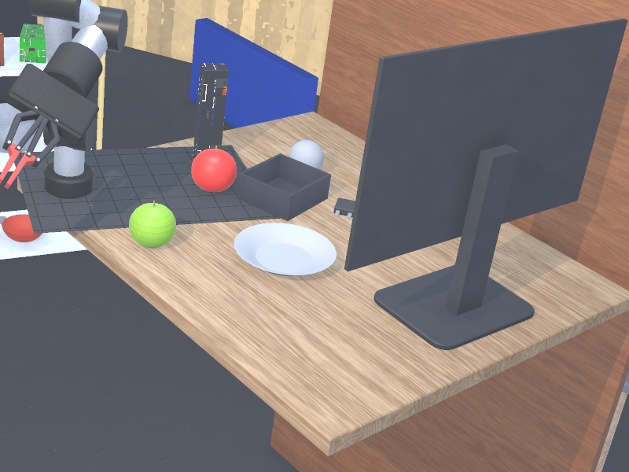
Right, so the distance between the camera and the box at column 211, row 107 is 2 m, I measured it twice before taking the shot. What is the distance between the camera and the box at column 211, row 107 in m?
2 m.
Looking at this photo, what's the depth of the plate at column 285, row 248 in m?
Approximately 1.8 m.
